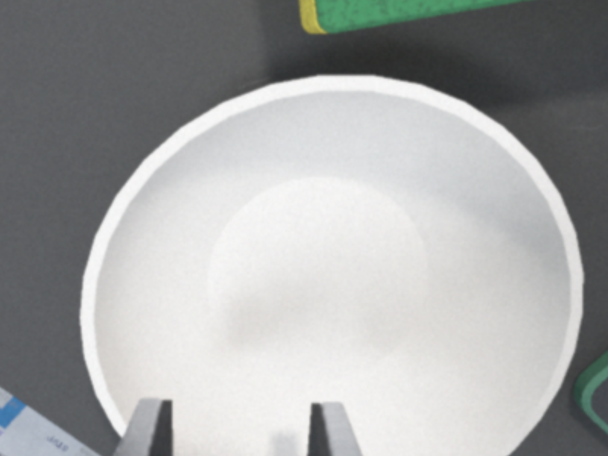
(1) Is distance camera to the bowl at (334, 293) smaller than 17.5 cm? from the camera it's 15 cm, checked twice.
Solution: Yes
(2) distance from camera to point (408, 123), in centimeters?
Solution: 12.3 cm from the camera.
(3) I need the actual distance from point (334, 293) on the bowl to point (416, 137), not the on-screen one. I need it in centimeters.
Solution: It comes to 4.5 cm.
